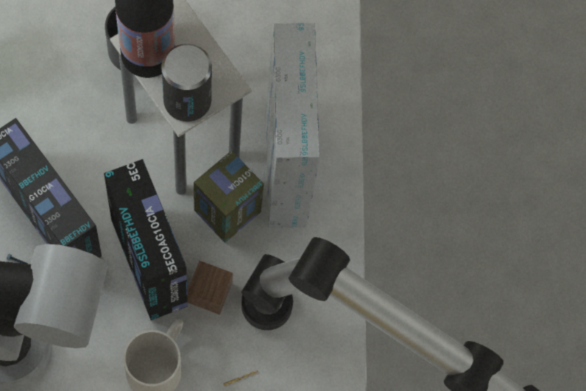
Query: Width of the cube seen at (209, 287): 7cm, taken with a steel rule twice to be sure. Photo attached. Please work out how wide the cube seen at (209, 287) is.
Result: 7cm
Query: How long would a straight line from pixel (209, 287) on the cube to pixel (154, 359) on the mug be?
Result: 17cm
